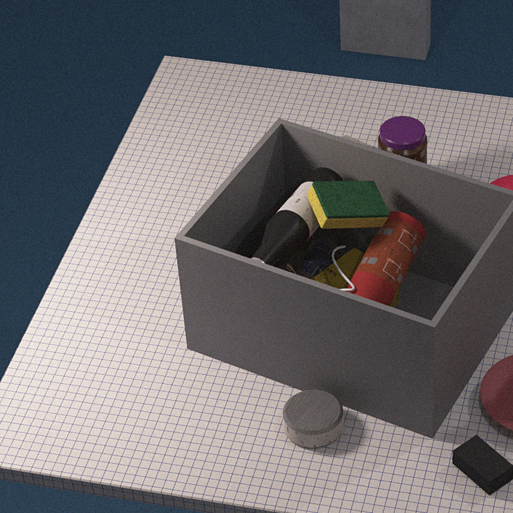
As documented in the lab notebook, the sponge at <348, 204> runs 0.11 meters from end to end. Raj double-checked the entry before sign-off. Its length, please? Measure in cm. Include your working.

Physical size = 11.0 cm (given)
There's nothing to calculate: the length is 11.0 cm.
